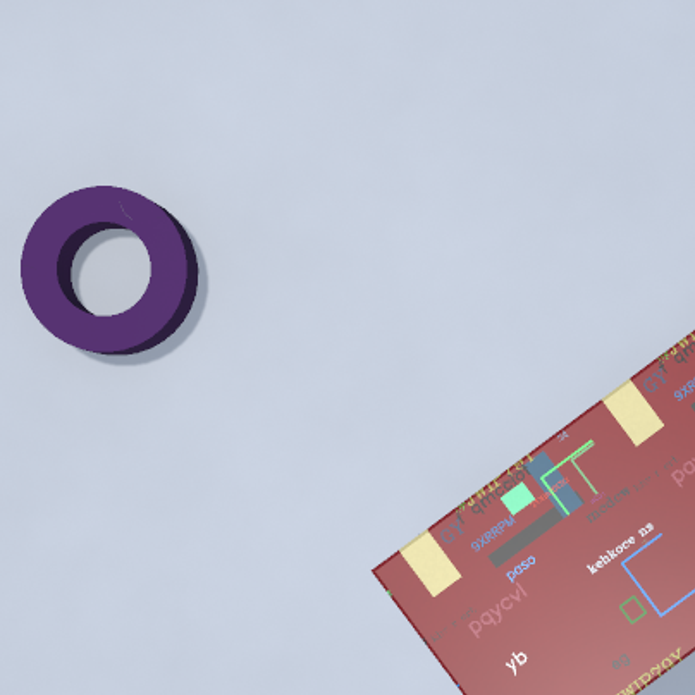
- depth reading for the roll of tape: 80.1cm
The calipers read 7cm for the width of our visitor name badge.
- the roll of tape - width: 5.9cm
